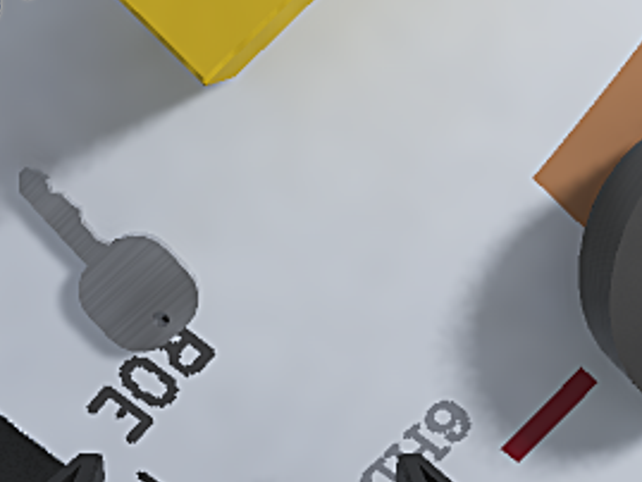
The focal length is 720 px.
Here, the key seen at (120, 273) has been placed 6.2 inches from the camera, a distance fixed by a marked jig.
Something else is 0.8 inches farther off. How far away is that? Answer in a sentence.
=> That comes to 7 inches.
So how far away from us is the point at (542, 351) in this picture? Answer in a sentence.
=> The depth is 6.7 inches.
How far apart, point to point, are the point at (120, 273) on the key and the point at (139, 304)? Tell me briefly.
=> 0.3 inches
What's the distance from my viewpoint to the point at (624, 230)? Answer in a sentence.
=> The camera is 5.6 inches from the point at (624, 230).
